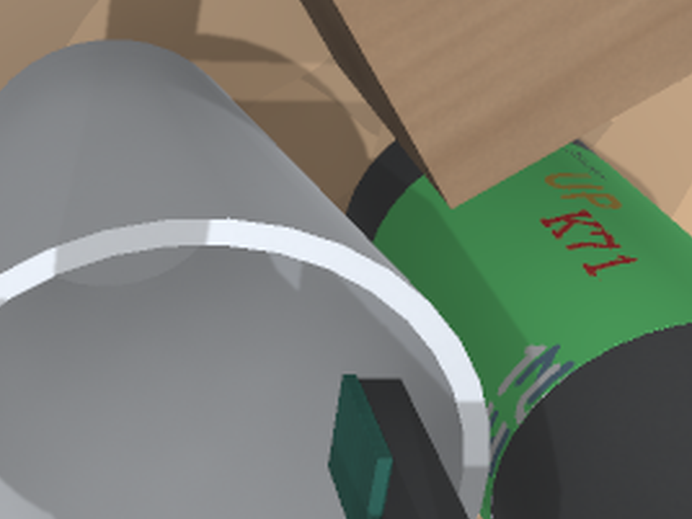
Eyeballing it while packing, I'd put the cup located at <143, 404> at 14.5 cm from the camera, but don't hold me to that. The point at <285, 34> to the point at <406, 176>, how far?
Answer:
About 3.2 cm.
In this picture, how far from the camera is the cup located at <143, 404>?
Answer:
About 18.6 cm.
